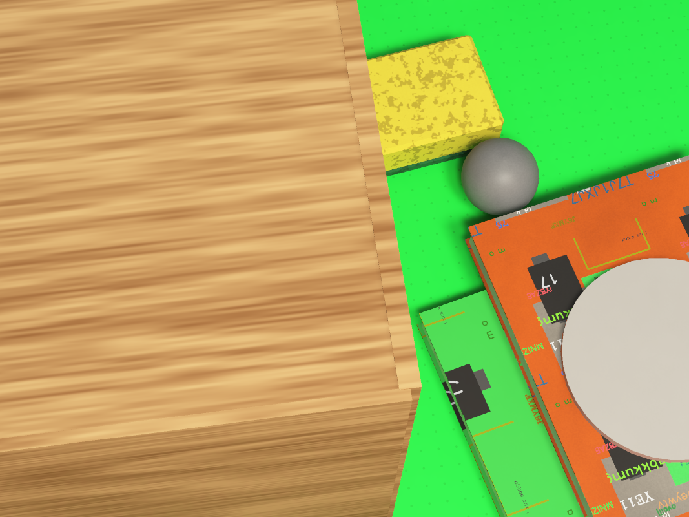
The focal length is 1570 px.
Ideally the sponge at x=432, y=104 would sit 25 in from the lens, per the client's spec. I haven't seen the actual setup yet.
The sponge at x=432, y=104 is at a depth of 32 in.
